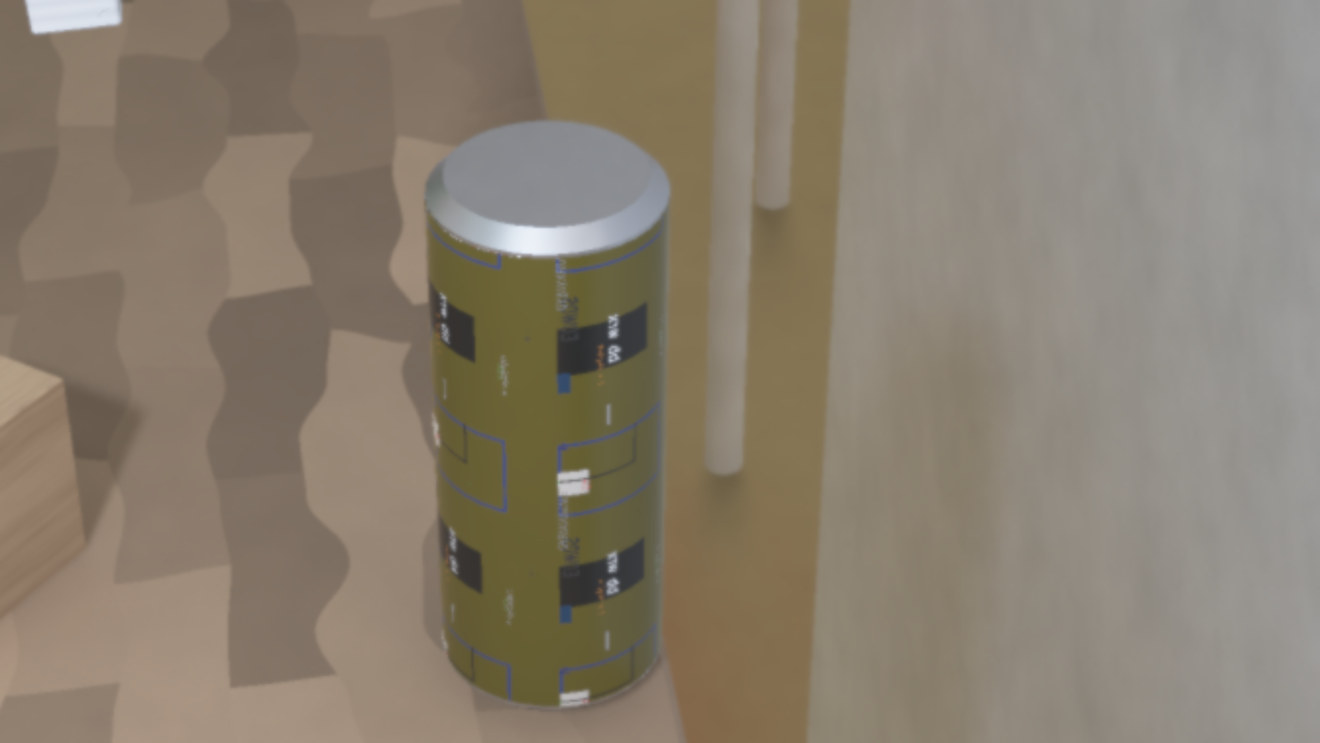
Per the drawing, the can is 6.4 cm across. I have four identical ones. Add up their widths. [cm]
25.6 cm
